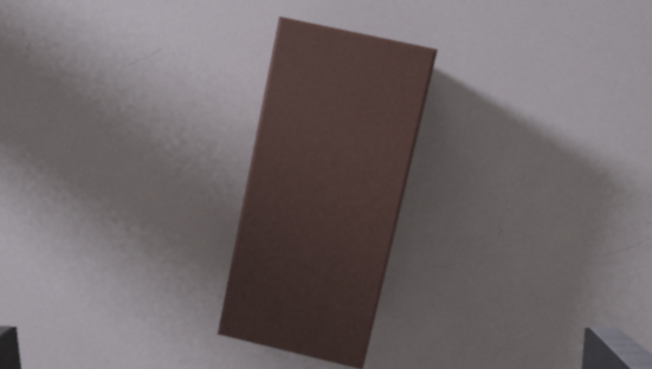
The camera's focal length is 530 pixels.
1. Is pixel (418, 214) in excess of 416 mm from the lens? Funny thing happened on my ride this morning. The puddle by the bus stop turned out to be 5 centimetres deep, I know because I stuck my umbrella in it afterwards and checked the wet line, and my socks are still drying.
no
